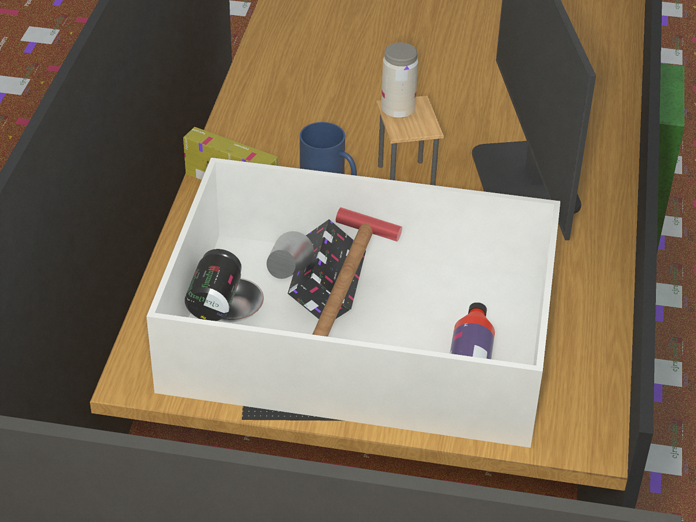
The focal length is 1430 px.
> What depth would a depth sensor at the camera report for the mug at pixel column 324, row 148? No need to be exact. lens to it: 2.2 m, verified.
2.2 m
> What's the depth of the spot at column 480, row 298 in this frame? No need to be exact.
Roughly 2.1 m
